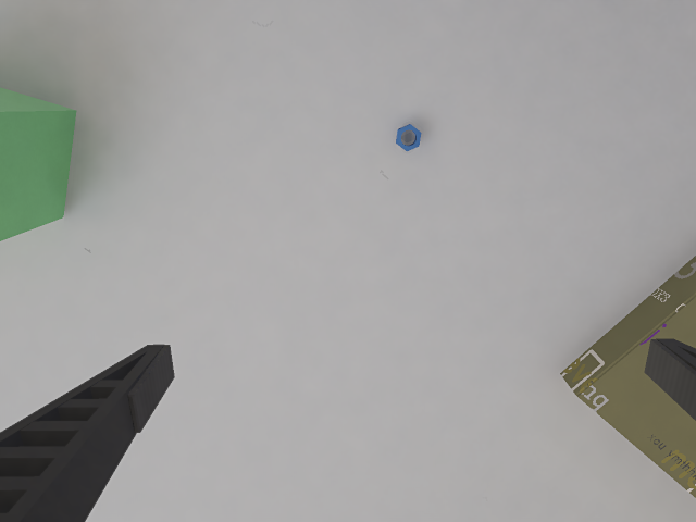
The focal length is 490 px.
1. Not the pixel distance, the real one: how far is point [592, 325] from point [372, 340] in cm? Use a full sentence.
The straight-line distance between point [592, 325] and point [372, 340] is 10 cm.
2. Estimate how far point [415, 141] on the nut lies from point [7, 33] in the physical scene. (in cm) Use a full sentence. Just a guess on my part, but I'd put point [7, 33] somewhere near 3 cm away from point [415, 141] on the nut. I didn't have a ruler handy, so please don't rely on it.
The segment joining point [415, 141] on the nut and point [7, 33] has a length of 17 cm.
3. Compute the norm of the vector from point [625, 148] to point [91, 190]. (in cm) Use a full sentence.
The distance from point [625, 148] to point [91, 190] is 23 cm.
